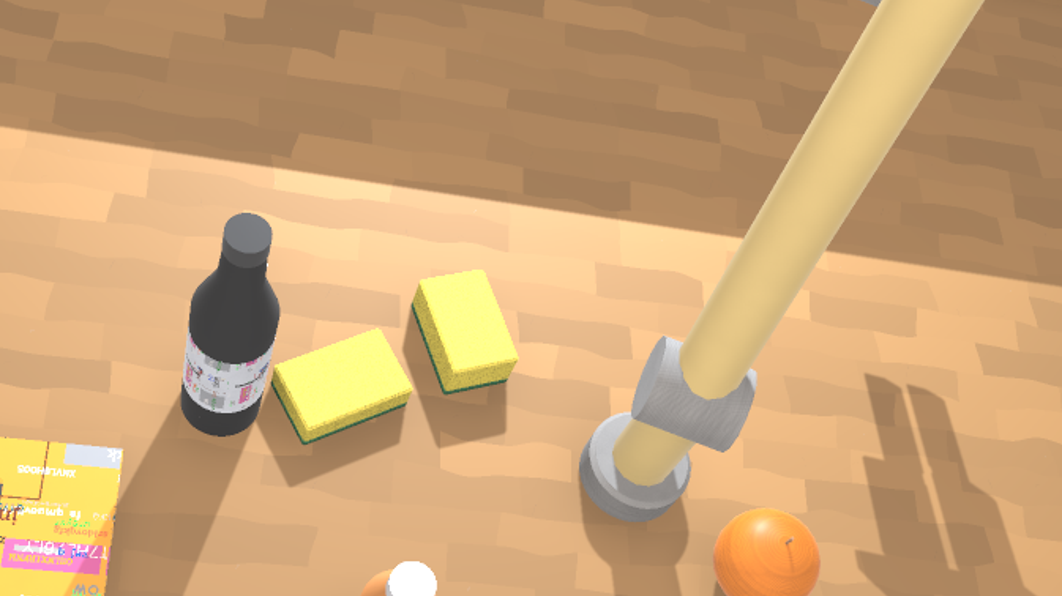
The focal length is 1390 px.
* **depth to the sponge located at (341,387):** 1053 millimeters
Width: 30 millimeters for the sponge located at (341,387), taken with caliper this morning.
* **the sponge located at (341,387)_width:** 30 millimeters
